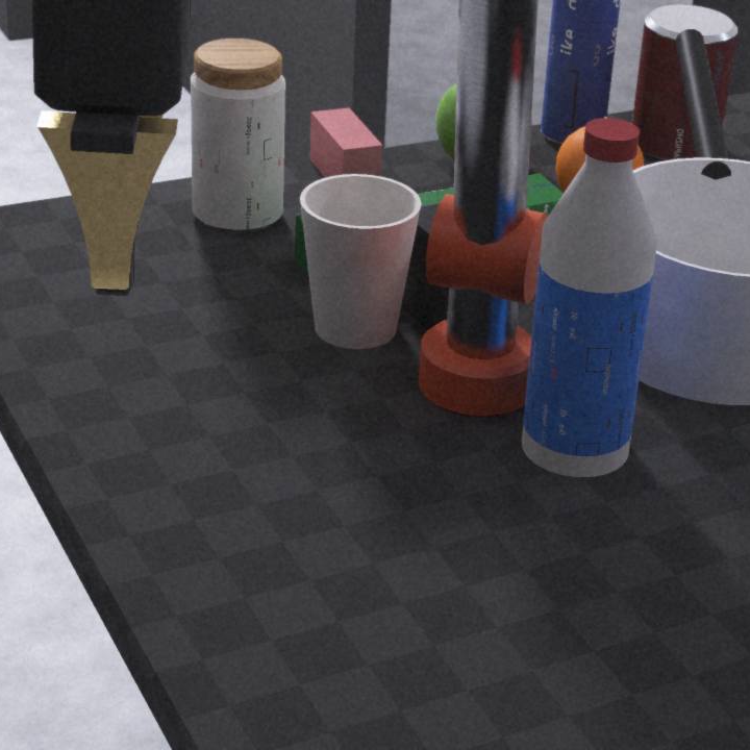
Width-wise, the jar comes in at 6.3 centimetres.
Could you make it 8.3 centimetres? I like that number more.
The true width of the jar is 6.3 centimetres.
